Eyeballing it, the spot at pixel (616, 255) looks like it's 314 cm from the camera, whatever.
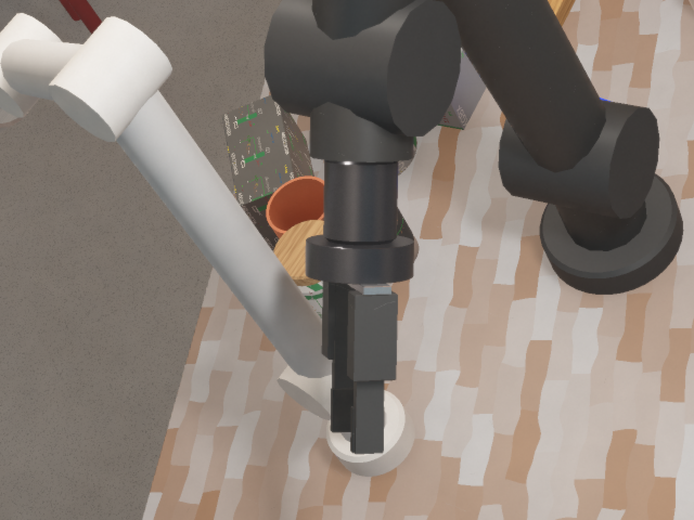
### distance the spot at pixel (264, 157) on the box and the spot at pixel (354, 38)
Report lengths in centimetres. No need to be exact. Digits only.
52

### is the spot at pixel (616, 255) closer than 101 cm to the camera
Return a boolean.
false

